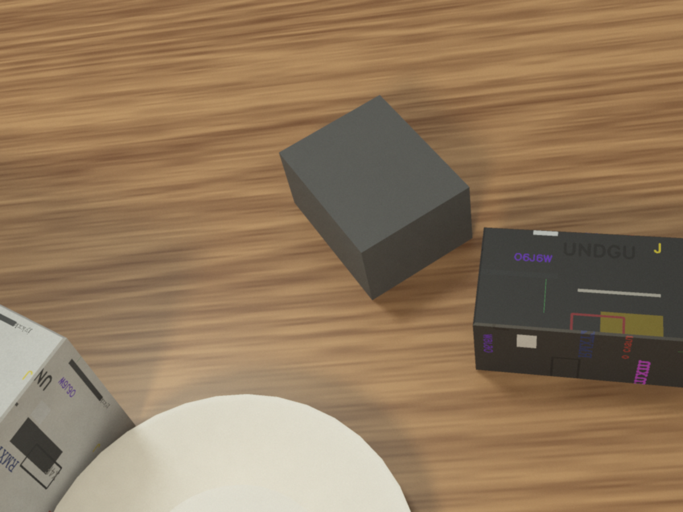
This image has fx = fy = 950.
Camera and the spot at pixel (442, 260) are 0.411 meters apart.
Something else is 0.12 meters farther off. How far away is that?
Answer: 0.531 meters
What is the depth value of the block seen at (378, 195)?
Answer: 0.39 meters
